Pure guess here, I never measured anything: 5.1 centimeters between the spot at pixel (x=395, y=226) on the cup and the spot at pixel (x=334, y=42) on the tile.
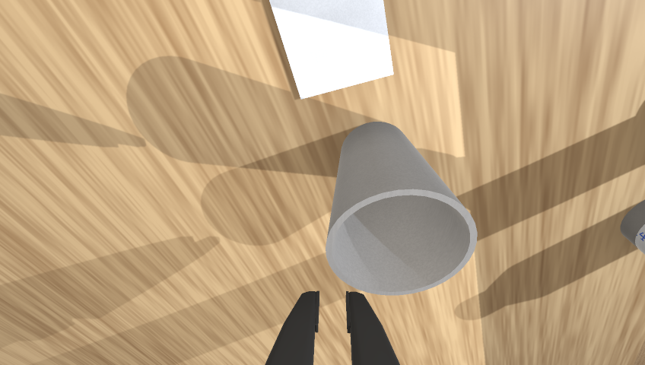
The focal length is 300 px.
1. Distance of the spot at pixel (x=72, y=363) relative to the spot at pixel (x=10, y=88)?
Straight line: 38.4 centimeters.
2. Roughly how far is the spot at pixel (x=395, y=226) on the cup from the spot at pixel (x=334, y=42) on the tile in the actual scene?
Roughly 11.5 centimeters in a straight line.
